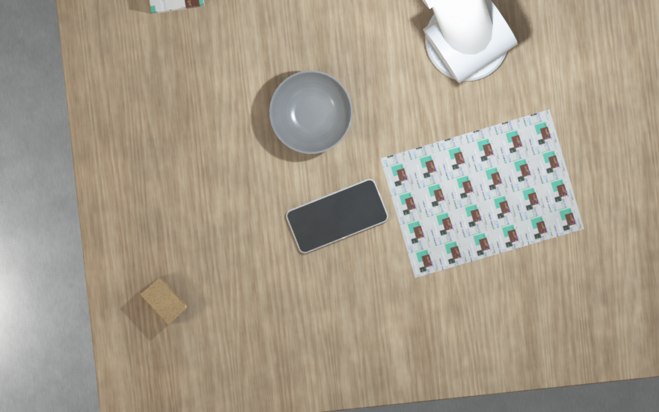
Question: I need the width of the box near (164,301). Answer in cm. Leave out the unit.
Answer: 4

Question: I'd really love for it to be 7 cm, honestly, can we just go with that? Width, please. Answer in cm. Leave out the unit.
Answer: 4

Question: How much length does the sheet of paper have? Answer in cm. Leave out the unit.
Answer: 30

